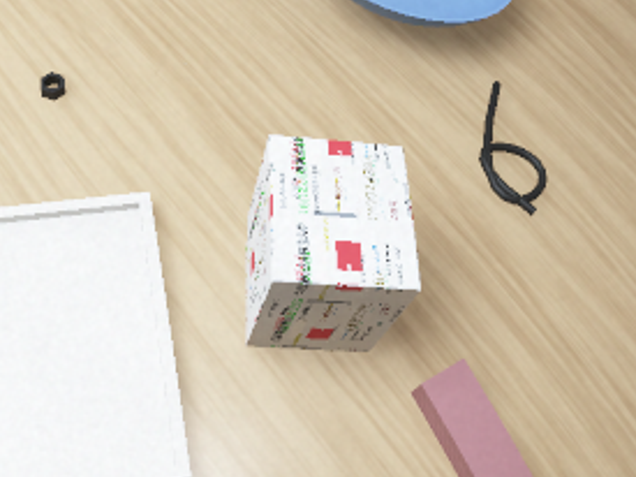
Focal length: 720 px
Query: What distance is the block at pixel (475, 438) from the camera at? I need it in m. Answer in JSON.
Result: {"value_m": 0.38}
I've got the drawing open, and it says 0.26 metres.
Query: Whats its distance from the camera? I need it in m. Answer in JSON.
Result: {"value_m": 0.26}
